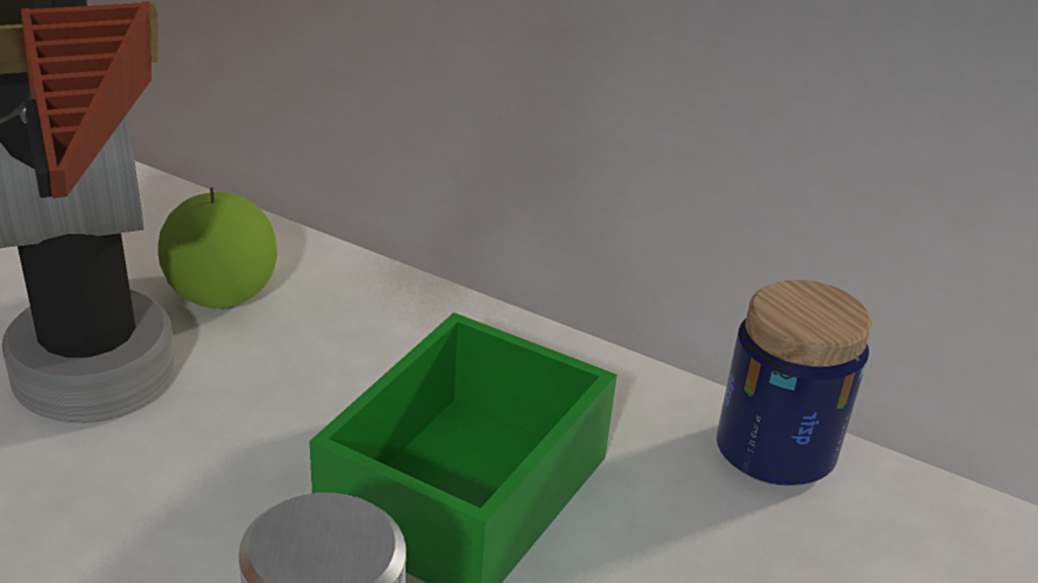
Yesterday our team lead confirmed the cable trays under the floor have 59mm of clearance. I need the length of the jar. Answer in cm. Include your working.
Depth ≈ 67.8 cm
Edges: (768, 482), (818, 282)
Span in pixels = √((818 − 768)² + (482 − 282)²) = 206 px
Focal length ≈ 1260 px
True span = depth × span in pixels ÷ focal length = 67.8 × 206 ÷ 1260 = 11.1 cm
